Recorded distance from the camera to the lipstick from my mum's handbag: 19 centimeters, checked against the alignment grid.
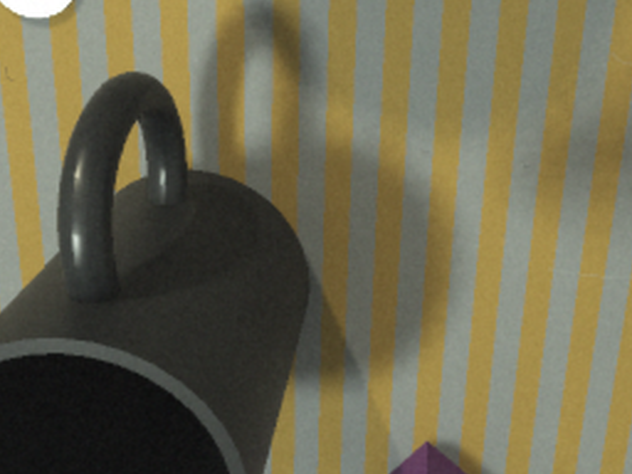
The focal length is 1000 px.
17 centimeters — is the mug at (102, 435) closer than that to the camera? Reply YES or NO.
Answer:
NO
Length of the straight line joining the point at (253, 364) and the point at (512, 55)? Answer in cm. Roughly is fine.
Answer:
11
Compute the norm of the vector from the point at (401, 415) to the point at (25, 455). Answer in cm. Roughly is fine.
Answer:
11
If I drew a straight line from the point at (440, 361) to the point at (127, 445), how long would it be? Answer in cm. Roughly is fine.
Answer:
9
